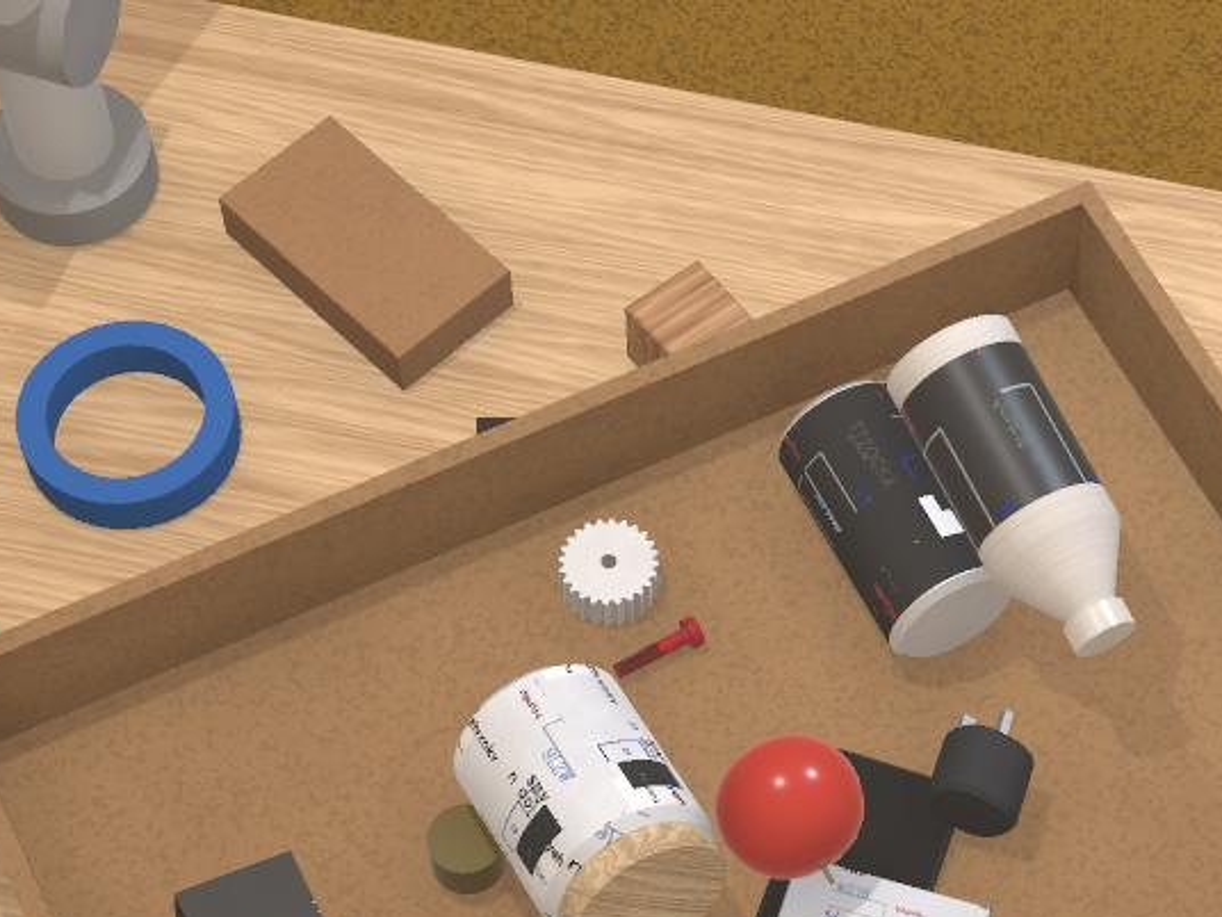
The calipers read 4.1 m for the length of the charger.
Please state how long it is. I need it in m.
4.1 m can't be right. It looks like about 0.06 m.

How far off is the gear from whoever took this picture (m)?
1.52 m, roughly.

